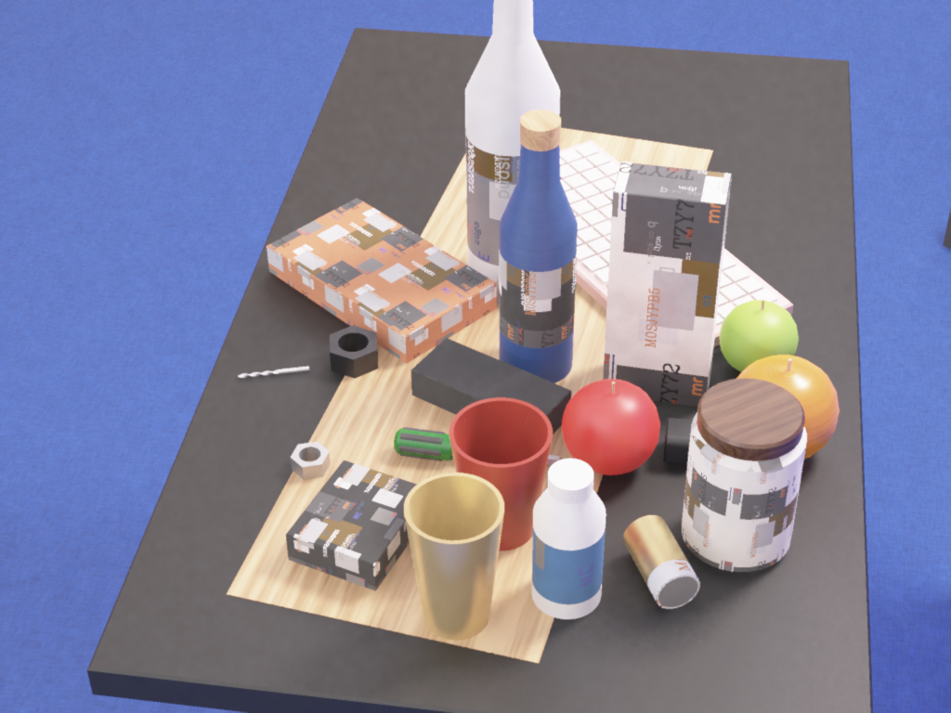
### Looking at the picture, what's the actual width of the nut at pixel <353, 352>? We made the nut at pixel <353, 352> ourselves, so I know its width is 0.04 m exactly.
0.04 m

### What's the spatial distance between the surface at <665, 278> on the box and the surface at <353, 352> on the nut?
0.28 m

